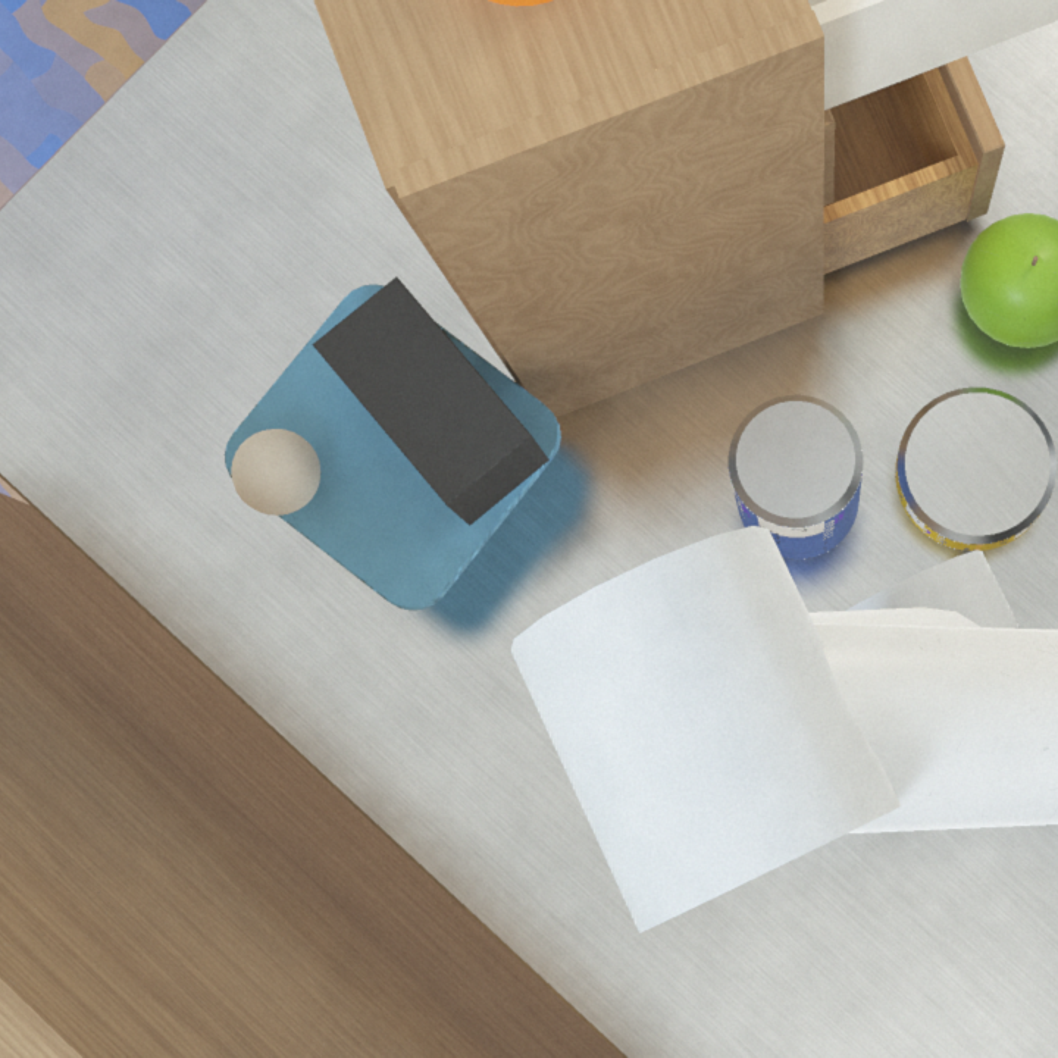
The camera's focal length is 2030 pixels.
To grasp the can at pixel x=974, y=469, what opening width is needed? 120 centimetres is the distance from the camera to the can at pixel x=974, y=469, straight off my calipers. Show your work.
Depth ≈ 120.0 cm (your figure)
Edge pixels: (917, 526), (1033, 411)
Apparent span = √((1033 − 917)² + (526 − 411)²) = 163 px
Actual span = depth × apparent span / focal length = 120.0 × 163 / 2030 = 9.6 cm
